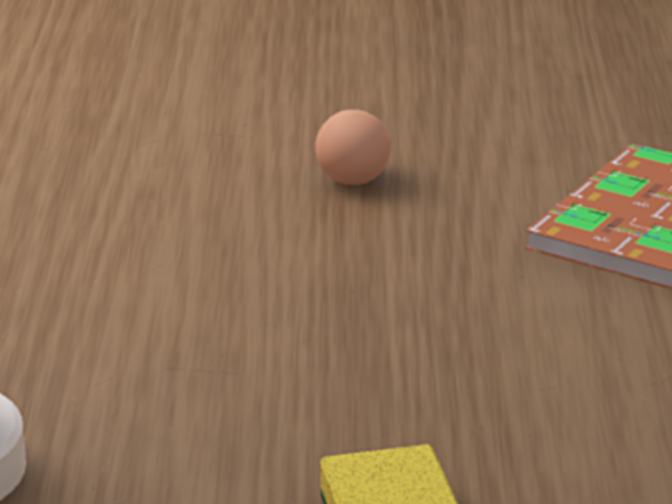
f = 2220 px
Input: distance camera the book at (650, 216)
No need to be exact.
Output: 1.6m
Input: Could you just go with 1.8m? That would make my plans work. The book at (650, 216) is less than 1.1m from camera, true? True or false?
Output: false
